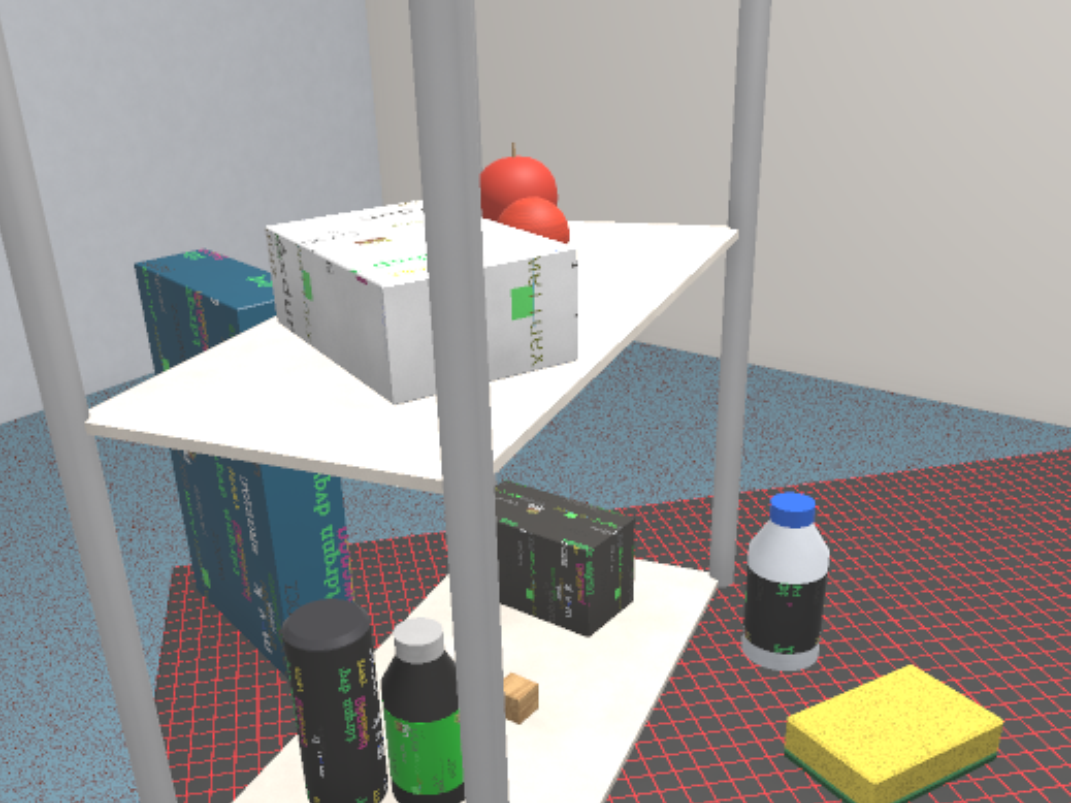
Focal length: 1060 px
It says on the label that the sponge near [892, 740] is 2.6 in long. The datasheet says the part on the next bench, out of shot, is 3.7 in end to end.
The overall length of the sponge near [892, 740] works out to 2.6 in.
